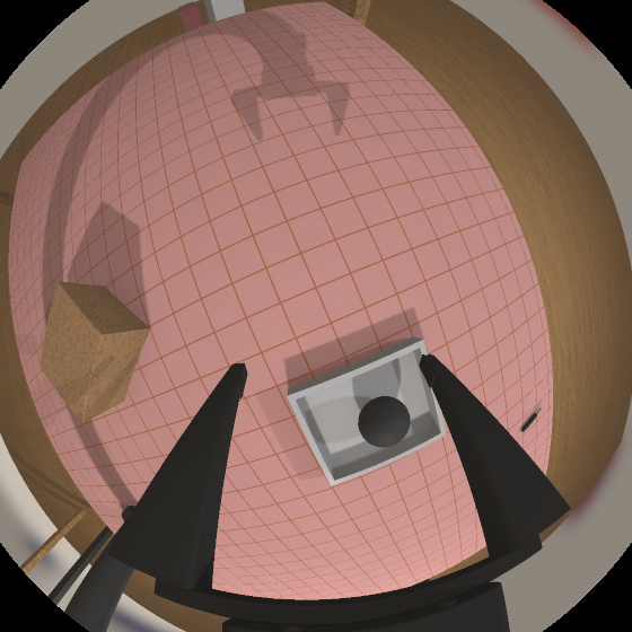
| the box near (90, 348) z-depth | 0.16 metres |
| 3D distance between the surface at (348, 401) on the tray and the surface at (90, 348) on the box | 0.28 metres |
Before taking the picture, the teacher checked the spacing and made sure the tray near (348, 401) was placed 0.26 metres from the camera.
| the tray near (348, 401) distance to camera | 0.26 metres |
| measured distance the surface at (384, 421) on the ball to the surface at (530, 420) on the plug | 0.33 metres |
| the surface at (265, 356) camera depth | 0.26 metres |
